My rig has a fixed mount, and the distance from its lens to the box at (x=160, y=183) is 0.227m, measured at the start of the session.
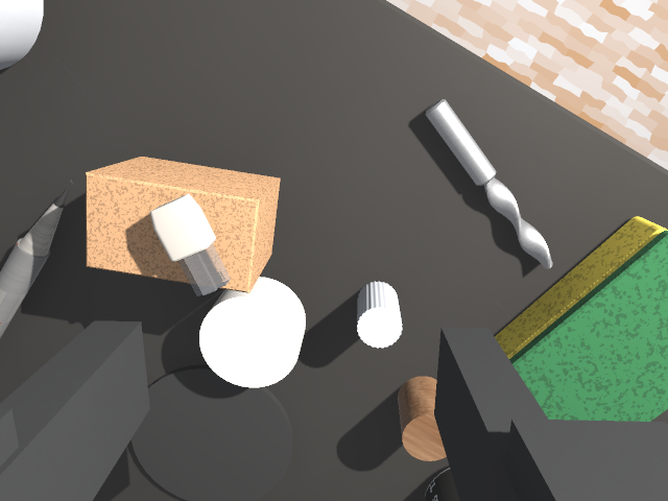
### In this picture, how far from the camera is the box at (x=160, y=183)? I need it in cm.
22.7 centimeters

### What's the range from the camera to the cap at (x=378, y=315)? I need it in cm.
26.4 centimeters

